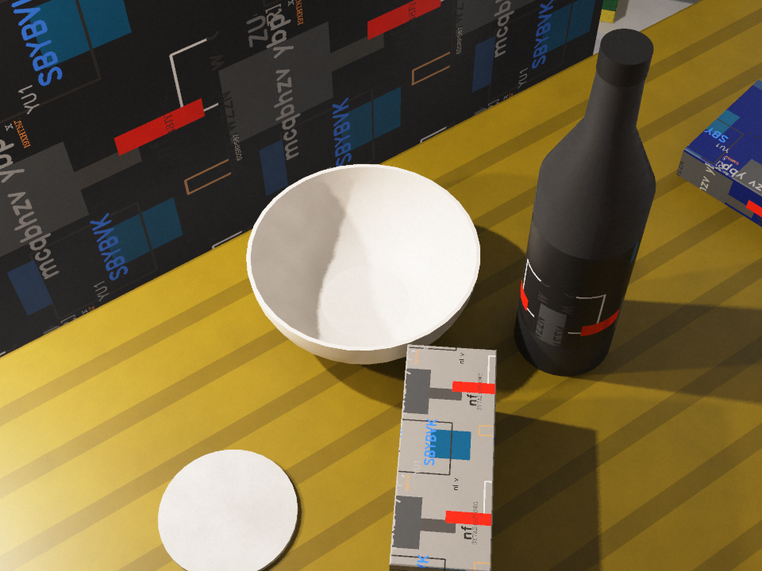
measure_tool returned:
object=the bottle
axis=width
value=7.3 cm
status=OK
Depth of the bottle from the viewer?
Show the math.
True span ≈ 7.3 cm, as given
Edges: (537, 186), (647, 217)
Span in pixels = √((647 − 537)² + (217 − 186)²) = 114 px
Focal length ≈ 1100 px
Distance = focal length × true span ÷ span in pixels = 1100 × 7.3 ÷ 114 = 70.4 cm
